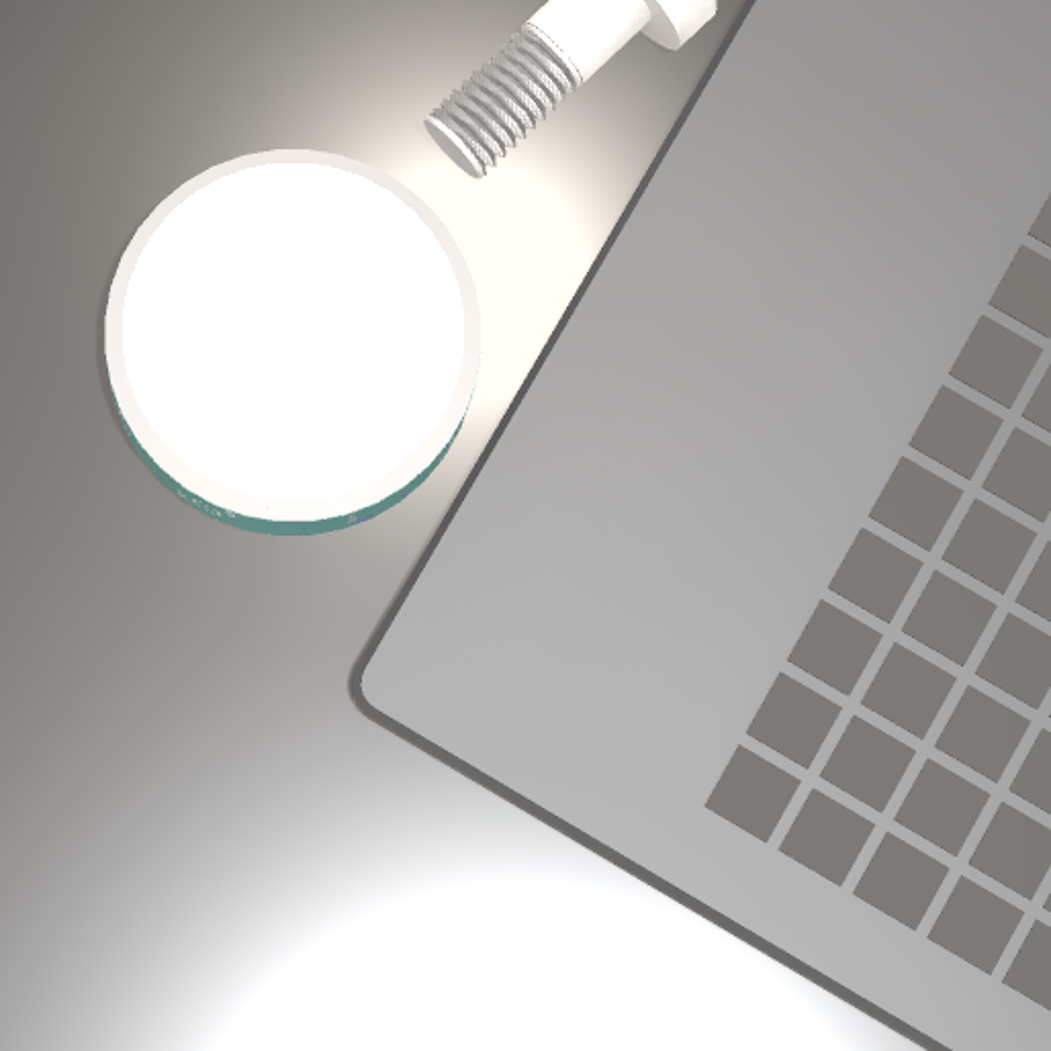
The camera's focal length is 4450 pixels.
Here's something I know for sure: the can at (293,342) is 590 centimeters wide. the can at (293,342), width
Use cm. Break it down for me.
590 centimeters can't be right, so I'll go by the picture.
Distance from the camera ≈ 99.9 cm
Opposite edges: (105, 342), (481, 342)
Span in the image = 481 - 105 = 376 px
Real span = distance from the camera · span in the image / focal length = 99.9 · 376 / 4450 = 8.4 cm
